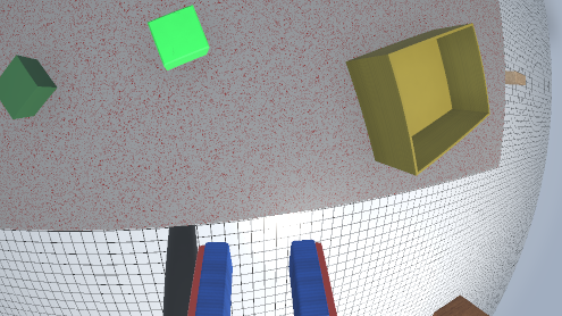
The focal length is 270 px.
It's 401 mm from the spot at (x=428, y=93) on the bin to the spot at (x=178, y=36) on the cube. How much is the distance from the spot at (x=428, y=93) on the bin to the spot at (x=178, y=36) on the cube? 401 mm
